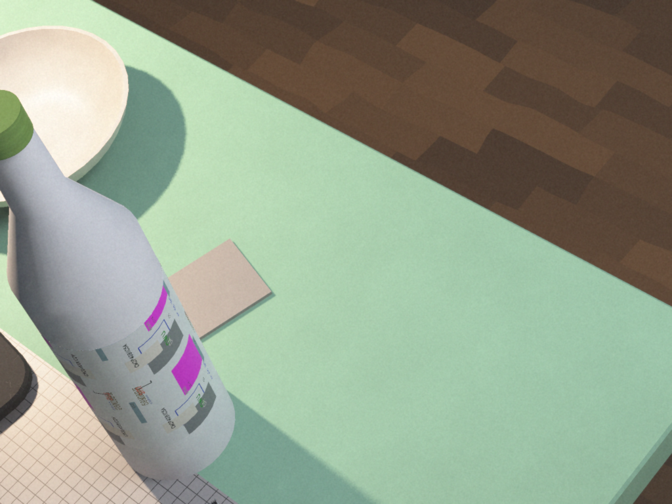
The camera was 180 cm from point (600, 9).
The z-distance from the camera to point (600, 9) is 180 cm.
